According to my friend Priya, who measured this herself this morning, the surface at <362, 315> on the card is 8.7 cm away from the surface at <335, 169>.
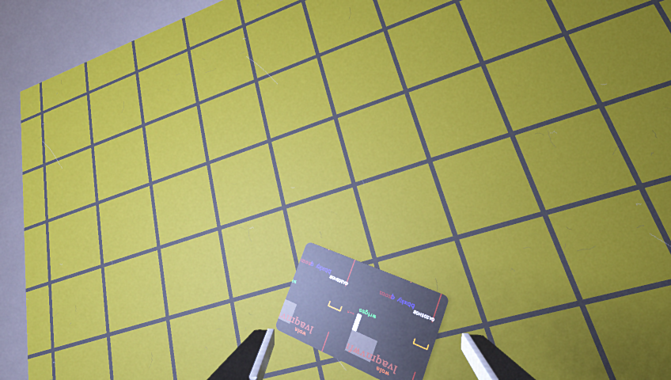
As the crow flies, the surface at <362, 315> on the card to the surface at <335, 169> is 8.7 cm.
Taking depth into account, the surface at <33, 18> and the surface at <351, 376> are 163.1 cm apart.
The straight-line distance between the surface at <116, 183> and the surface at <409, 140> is 21 cm.
